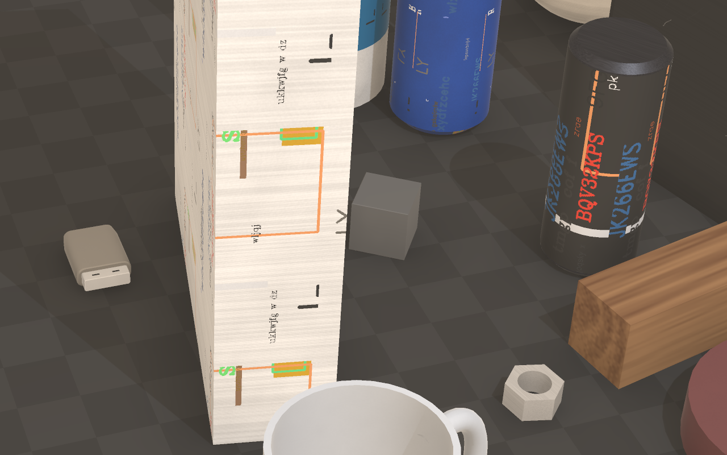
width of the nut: 0.03 meters
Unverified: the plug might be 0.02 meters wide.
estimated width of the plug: 0.03 meters
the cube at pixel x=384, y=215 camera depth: 0.96 meters
